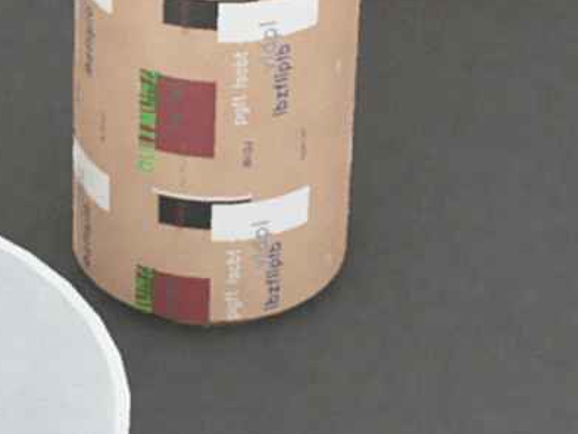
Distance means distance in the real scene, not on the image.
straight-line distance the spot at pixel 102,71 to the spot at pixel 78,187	5 cm
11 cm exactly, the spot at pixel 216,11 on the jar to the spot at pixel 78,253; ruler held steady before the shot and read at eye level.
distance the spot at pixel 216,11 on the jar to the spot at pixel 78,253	11 cm
